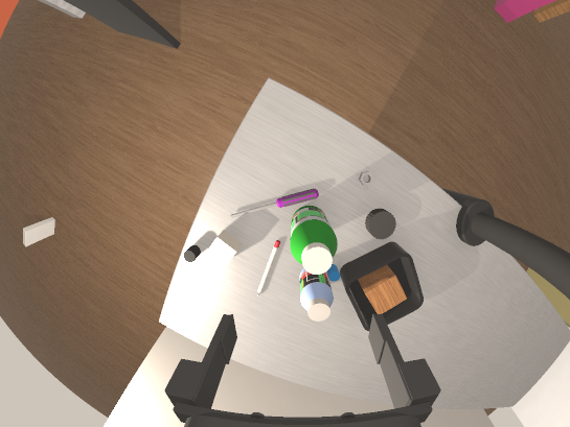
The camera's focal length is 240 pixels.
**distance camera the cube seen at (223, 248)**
34.9 centimeters

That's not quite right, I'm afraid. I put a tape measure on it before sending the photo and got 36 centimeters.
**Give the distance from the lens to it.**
36 centimeters

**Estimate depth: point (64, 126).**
120.7 centimeters

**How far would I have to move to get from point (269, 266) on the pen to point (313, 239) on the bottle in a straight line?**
16.2 centimeters

